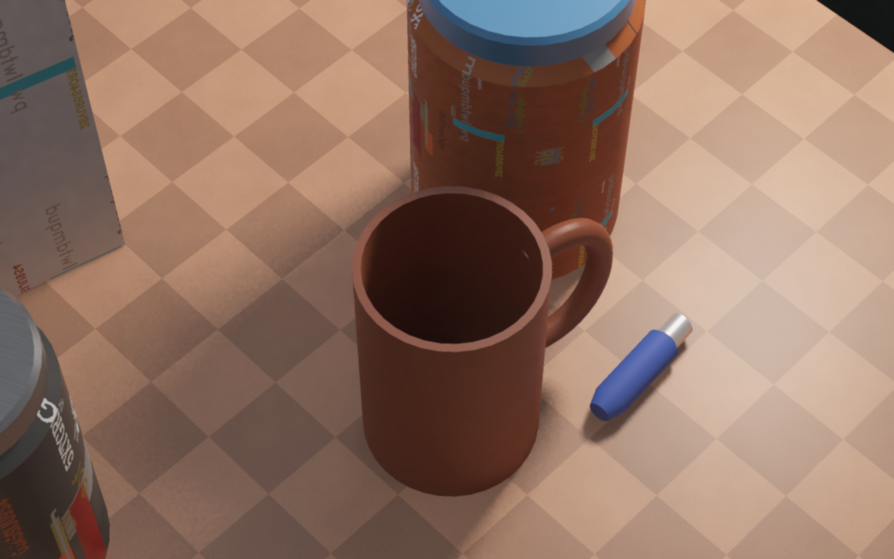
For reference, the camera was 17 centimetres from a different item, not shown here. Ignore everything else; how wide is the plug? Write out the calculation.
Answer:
Depth: about 72.6 cm
Edges: (628, 354), (654, 378)
Span in pixels = sqrt((654 - 628)^2 + (378 - 354)^2) = 35 px
Focal length: about 1870 px
Physical span = depth * span in pixels / focal length = 72.6 * 35 / 1870 = 1.4 cm
